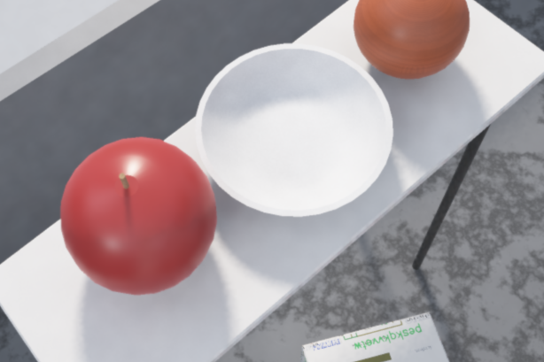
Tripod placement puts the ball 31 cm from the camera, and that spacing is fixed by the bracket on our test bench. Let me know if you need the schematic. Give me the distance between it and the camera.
31 cm

